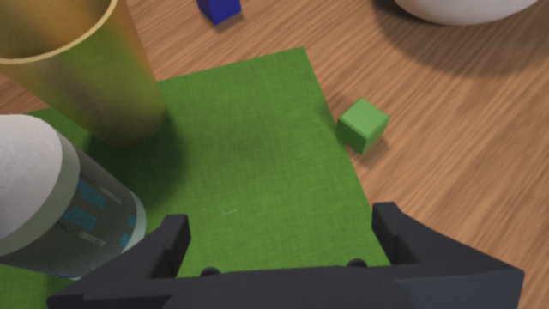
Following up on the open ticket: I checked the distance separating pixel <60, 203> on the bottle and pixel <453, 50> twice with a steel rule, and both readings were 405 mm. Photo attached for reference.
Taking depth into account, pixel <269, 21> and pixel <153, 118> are 194 mm apart.
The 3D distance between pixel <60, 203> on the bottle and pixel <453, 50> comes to 405 mm.
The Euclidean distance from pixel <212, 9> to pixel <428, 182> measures 309 mm.
